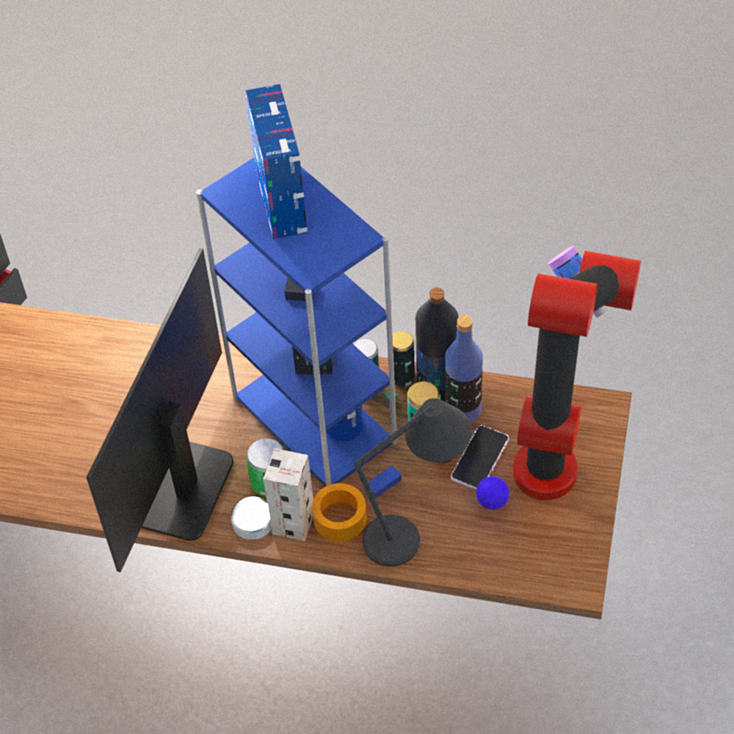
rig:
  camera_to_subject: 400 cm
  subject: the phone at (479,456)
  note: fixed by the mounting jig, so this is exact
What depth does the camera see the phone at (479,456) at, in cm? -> 400cm
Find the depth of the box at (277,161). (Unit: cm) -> 325cm
